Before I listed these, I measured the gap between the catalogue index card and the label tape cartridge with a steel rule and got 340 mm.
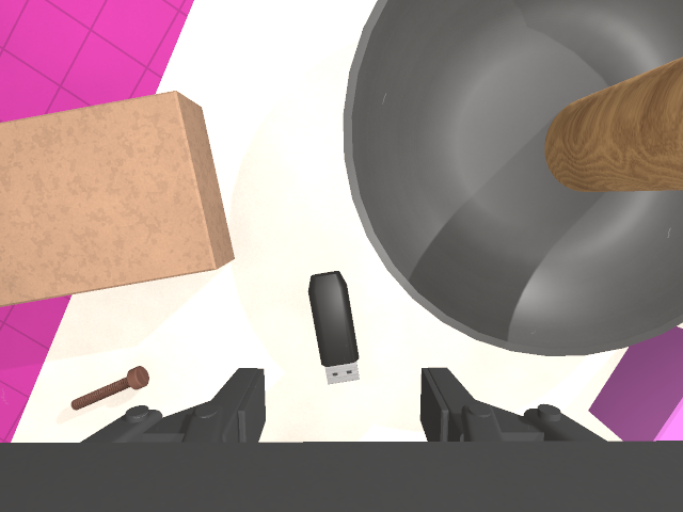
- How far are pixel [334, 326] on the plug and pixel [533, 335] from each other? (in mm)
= 77
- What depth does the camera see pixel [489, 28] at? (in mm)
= 152
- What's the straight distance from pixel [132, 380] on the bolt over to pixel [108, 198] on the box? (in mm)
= 79
